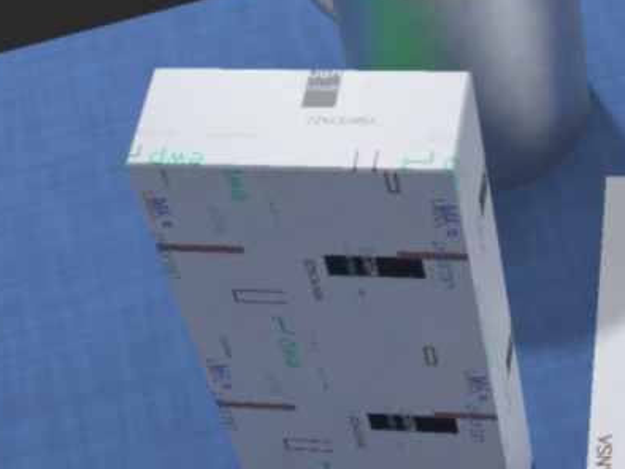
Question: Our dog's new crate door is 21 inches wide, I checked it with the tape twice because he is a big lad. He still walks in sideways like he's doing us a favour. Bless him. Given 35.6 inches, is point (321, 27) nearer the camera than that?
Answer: Yes.

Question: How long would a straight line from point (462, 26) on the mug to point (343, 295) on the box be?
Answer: About 6.1 inches.

